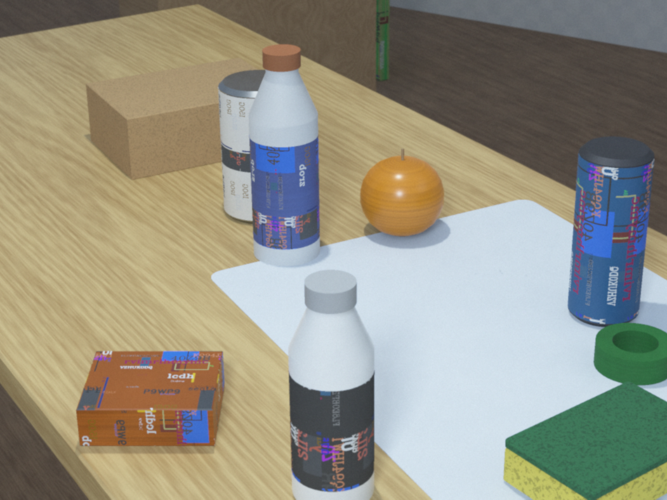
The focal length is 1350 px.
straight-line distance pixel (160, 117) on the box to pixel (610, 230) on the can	477 mm
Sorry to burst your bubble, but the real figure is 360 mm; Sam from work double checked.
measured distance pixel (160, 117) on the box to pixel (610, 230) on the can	360 mm
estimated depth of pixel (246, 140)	864 mm
